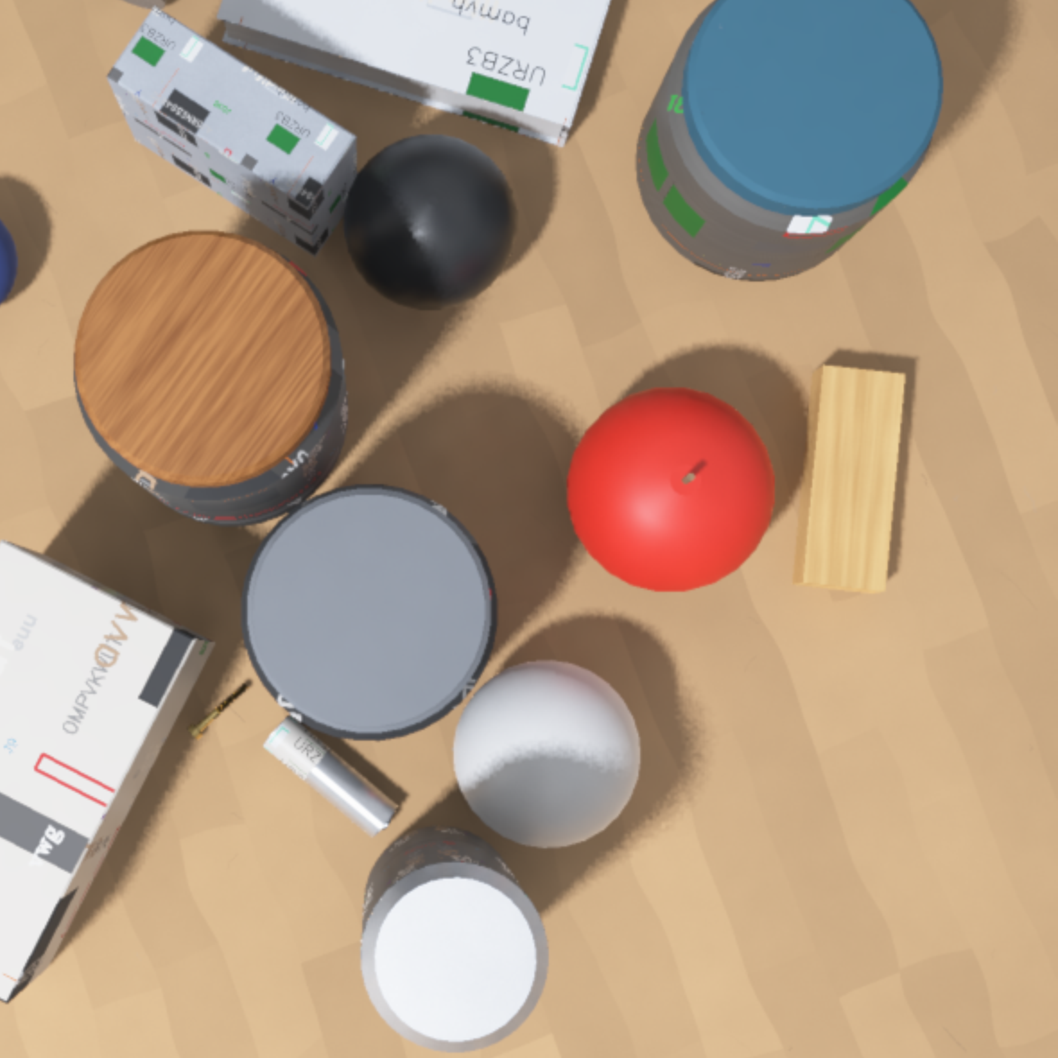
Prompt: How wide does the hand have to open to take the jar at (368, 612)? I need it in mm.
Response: 78 mm.

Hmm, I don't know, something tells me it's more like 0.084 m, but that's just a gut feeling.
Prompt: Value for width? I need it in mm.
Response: 78 mm.

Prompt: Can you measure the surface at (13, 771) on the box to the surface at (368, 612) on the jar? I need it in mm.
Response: 124 mm.

